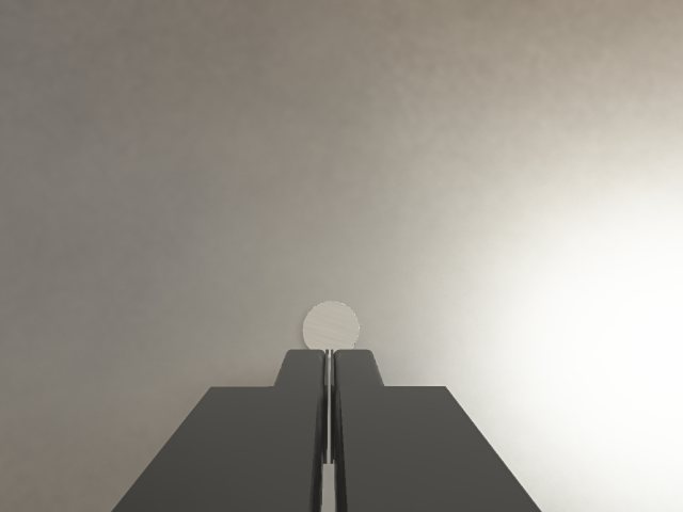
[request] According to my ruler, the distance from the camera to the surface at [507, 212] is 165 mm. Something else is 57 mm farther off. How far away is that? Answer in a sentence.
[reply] It works out to 222 mm.
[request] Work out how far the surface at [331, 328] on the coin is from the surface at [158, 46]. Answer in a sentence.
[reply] The distance from the surface at [331, 328] on the coin to the surface at [158, 46] is 198 mm.
